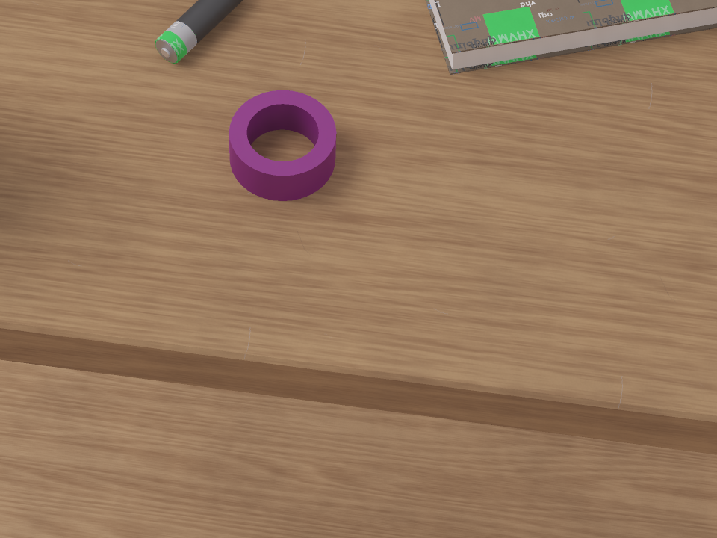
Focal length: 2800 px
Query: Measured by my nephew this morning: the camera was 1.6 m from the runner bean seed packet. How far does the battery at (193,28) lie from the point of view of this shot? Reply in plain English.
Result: About 1.28 m from the camera.
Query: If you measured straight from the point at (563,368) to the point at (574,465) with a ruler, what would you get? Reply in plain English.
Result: It's about 0.9 m.
